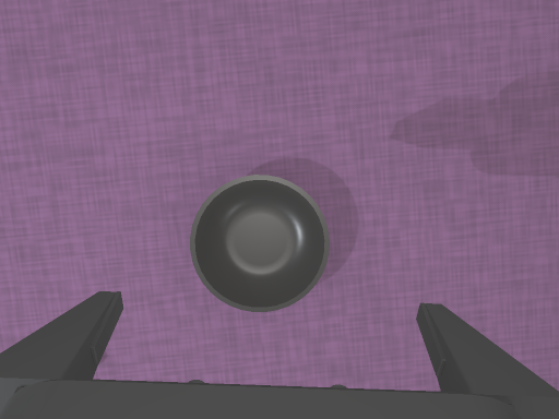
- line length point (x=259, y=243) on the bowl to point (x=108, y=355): 12 centimeters
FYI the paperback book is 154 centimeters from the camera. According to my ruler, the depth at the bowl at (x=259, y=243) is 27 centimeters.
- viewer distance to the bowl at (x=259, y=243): 27 centimeters
